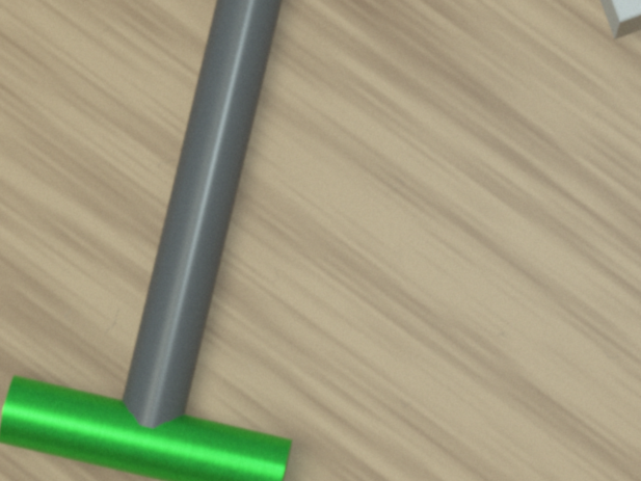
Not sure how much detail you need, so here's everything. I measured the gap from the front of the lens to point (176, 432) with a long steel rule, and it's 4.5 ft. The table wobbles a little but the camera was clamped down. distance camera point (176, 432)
4.5 ft.
